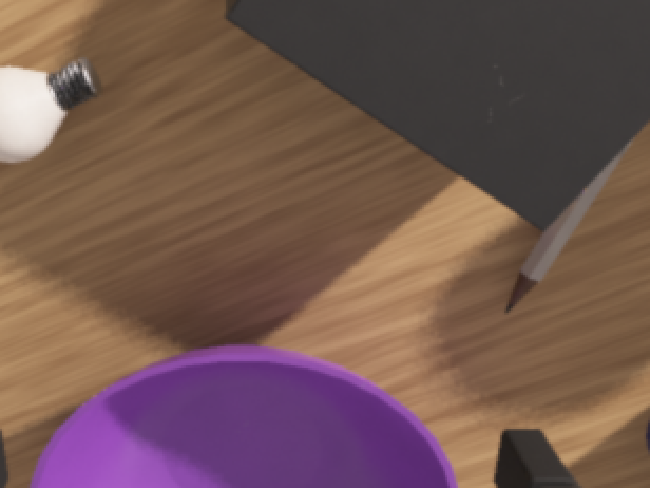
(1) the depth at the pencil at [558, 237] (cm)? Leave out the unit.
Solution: 28.7
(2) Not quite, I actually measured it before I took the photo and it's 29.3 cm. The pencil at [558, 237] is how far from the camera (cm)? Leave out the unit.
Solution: 29.3
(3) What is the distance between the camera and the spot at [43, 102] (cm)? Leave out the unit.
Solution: 22.8
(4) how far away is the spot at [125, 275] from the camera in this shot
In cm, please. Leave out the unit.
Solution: 28.9
